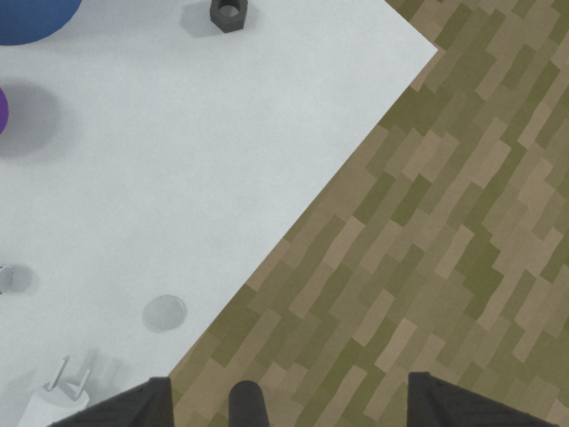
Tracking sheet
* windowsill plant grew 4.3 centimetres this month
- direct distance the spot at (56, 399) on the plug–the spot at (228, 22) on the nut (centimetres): 20.8
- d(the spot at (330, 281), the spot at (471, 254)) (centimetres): 42.5
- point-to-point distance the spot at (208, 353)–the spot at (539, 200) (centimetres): 105.2
